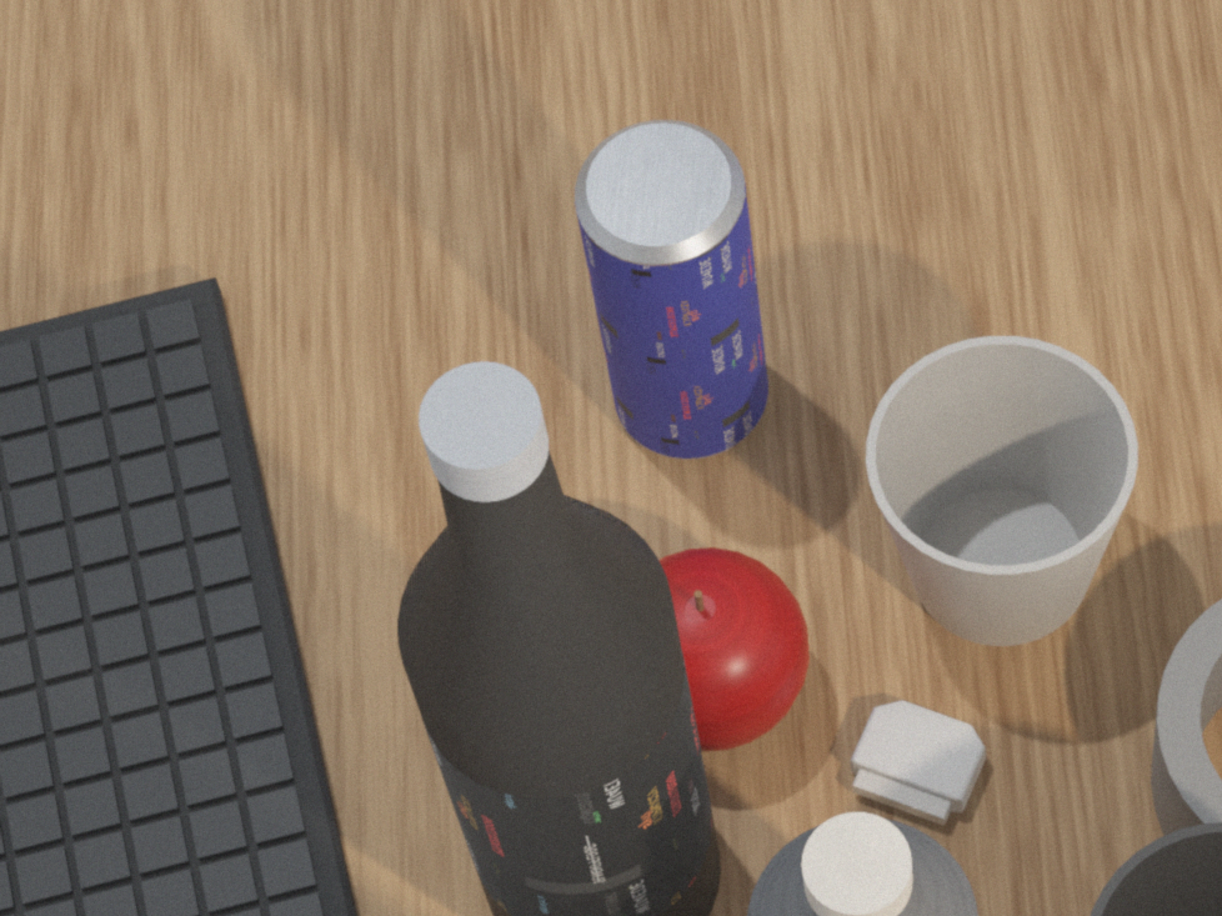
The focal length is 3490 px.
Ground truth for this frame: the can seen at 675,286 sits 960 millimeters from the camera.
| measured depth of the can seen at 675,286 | 960 millimeters |
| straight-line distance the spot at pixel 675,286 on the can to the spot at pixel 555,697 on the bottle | 176 millimeters |
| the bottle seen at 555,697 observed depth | 823 millimeters |
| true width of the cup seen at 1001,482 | 74 millimeters |
